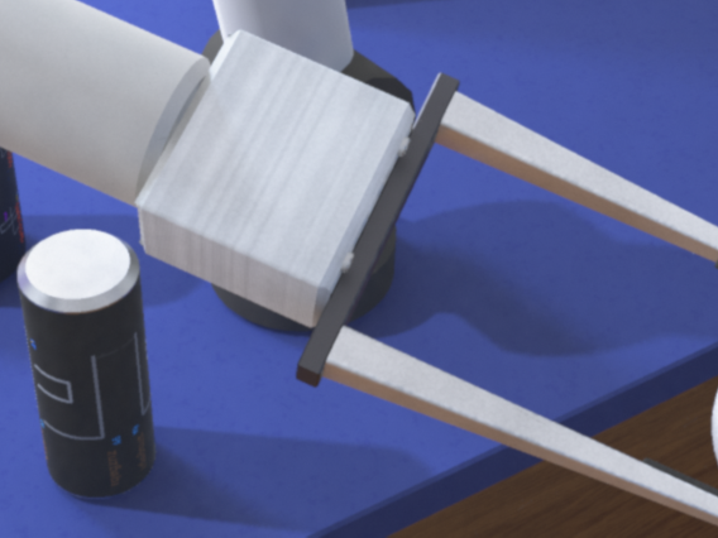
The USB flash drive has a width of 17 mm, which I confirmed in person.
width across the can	52 mm.
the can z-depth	696 mm.
